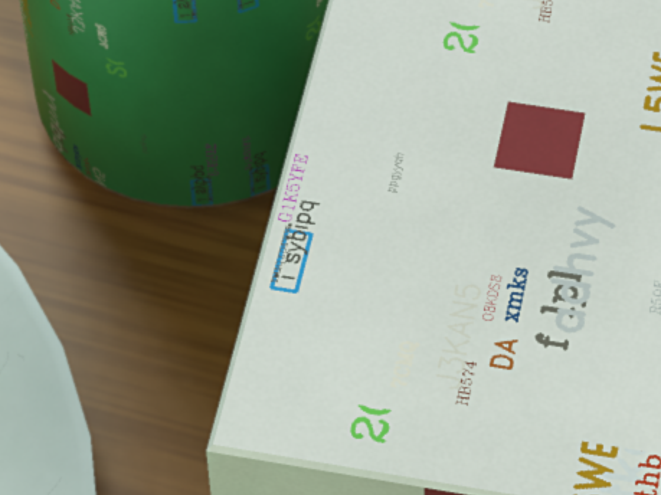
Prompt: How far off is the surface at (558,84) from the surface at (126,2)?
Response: approximately 6.2 inches

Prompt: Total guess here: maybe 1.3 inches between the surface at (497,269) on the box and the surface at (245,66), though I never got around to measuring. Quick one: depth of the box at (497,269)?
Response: approximately 17.2 inches

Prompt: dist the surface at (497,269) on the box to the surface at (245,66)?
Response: approximately 7.3 inches

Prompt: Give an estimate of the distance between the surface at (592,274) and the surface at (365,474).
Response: approximately 1.9 inches

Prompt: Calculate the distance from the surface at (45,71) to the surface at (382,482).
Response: approximately 9.5 inches

